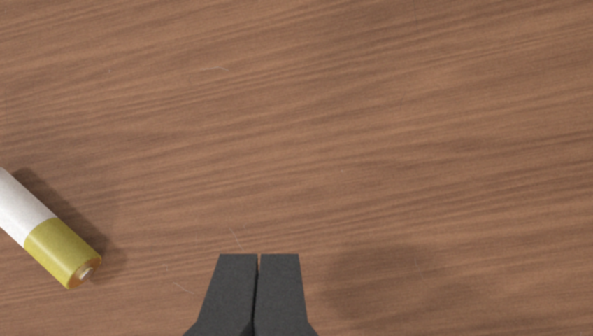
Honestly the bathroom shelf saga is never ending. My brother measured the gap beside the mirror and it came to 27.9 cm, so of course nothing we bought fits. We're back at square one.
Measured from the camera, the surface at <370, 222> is 15.5 cm away.
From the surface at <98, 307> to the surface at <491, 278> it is 13 cm.
